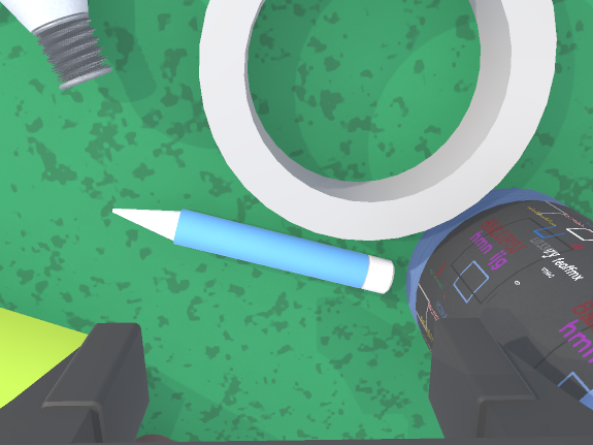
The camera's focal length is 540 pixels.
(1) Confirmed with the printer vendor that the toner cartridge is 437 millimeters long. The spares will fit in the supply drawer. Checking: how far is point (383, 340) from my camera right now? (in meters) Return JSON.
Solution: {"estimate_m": 0.213}
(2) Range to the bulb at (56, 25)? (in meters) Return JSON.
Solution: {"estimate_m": 0.148}
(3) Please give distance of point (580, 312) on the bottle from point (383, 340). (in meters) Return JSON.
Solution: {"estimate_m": 0.101}
